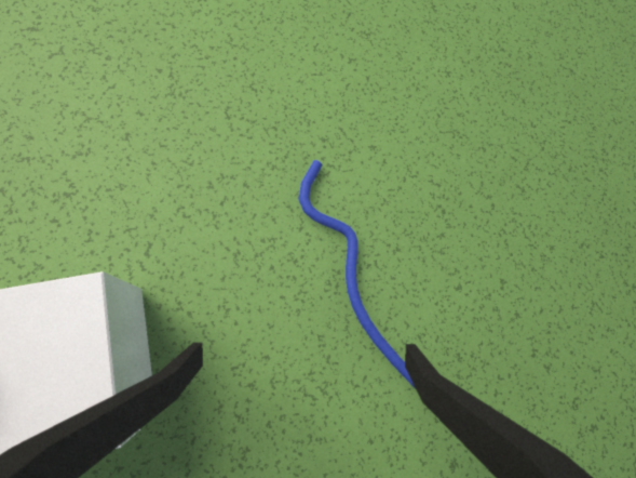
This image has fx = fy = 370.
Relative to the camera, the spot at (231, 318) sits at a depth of 0.21 meters.
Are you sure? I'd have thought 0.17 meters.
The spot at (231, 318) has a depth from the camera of 0.21 meters.
